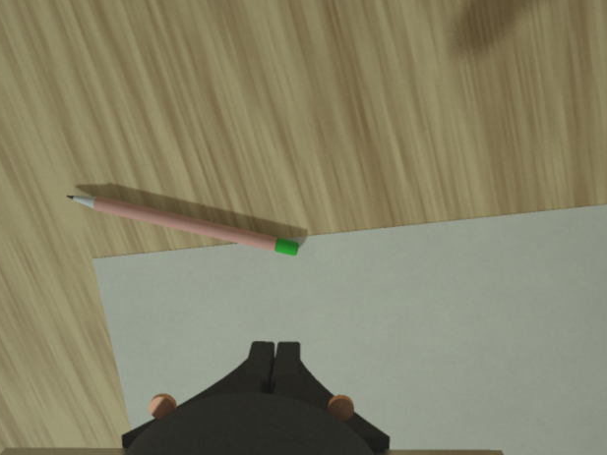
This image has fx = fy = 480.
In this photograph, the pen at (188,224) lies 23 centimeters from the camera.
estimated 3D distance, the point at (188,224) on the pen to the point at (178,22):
9 centimeters
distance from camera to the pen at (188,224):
23 centimeters
